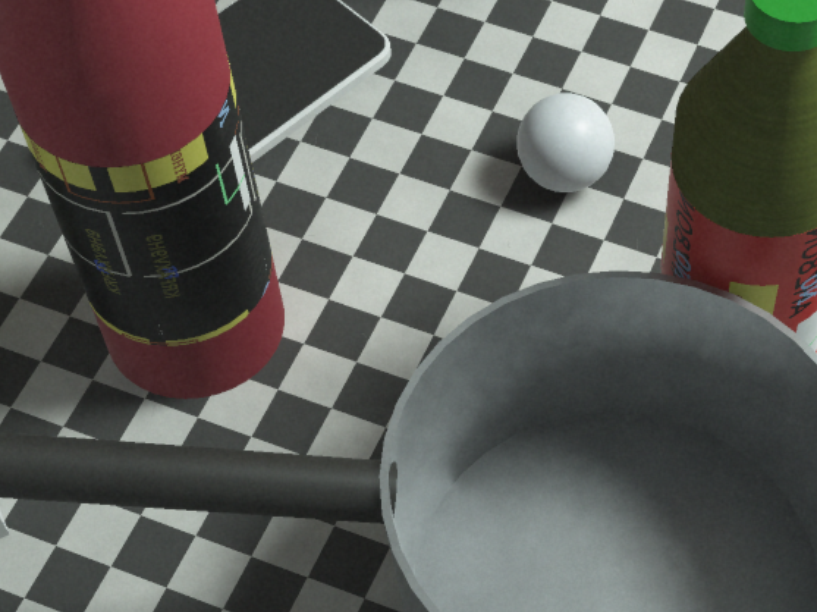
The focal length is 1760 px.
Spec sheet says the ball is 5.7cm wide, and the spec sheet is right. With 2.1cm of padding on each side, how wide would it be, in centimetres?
9.9cm
